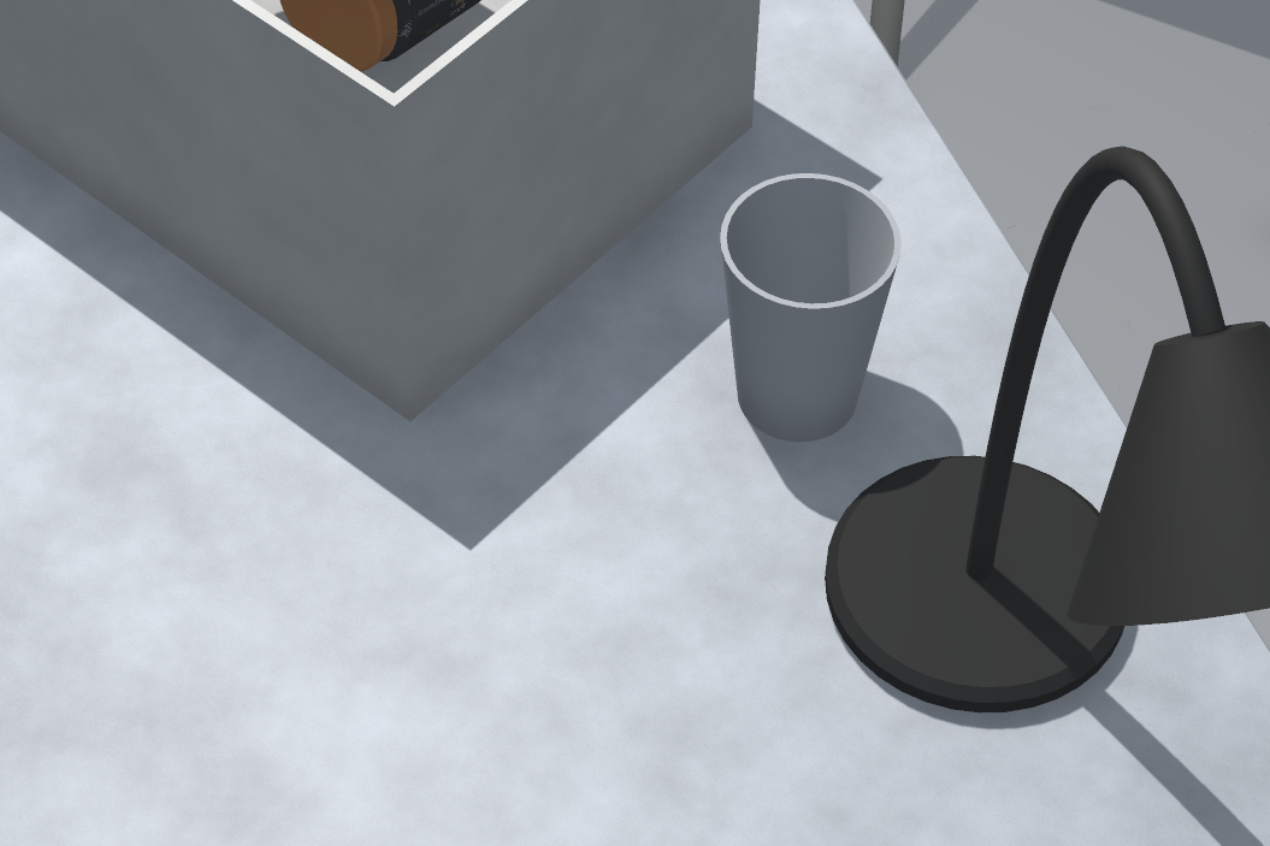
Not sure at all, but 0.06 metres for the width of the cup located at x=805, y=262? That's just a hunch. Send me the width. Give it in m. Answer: ~0.07 metres
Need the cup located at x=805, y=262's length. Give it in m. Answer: ~0.13 metres
